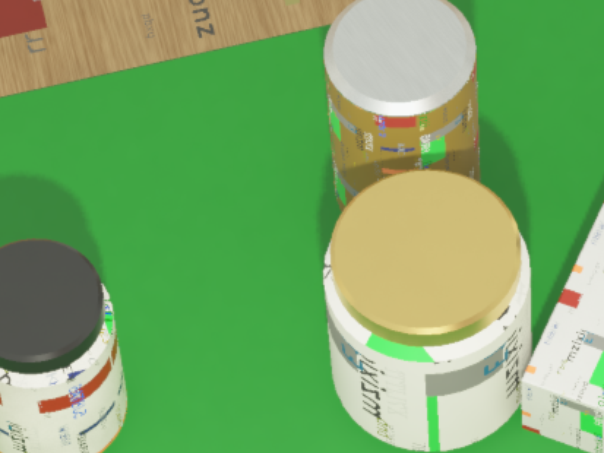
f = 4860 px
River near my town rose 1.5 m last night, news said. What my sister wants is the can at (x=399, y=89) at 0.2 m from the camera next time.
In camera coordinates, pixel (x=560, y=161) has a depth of 2.21 m.
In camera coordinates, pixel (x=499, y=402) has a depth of 2.12 m.
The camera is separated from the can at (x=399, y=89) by 2.09 m.
